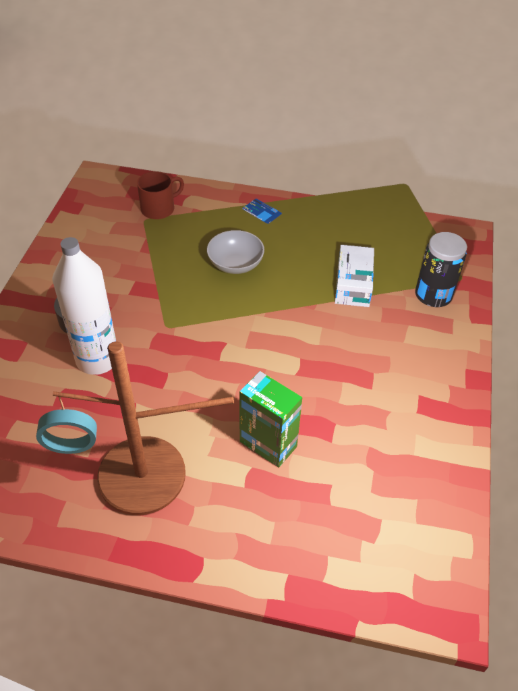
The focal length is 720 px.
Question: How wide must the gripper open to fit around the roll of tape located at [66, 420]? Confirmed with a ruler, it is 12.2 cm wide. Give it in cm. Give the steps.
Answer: Physical size ≈ 12.2 cm, as given
There's nothing to calculate: the width is 12.2 cm.
